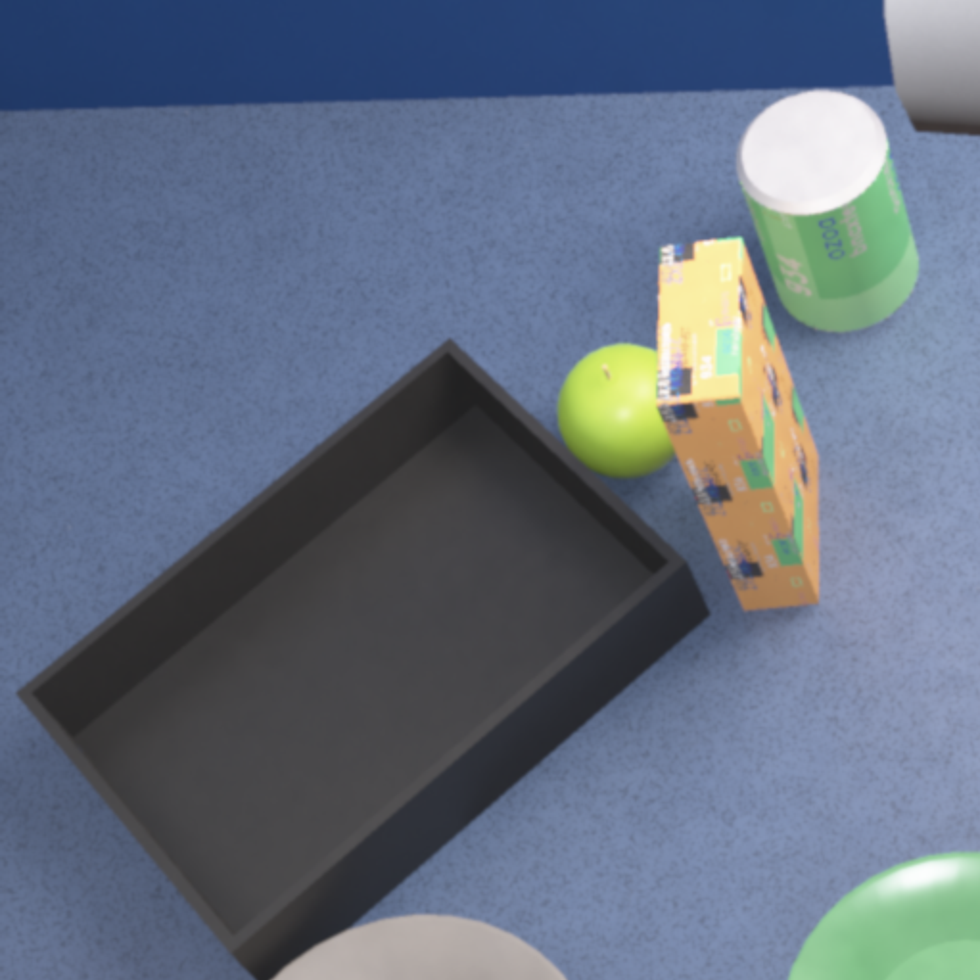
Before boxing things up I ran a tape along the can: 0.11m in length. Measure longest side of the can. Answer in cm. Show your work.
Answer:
Real span = 11.0 cm, as given
No estimate is needed, so the answer is 11.0 cm.
